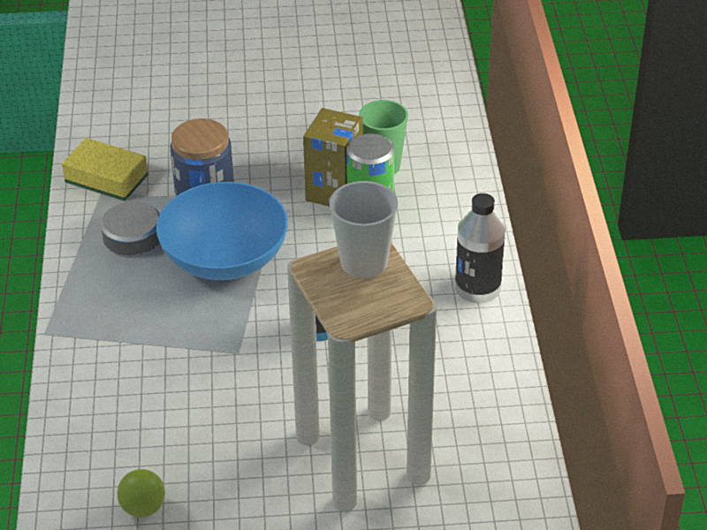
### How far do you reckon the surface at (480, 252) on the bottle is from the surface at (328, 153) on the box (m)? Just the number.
0.3

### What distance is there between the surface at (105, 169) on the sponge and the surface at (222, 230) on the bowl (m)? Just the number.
0.2

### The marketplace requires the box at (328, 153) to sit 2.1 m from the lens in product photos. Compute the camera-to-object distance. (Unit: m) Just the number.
2.2

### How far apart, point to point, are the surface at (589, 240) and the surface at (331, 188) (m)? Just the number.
0.4

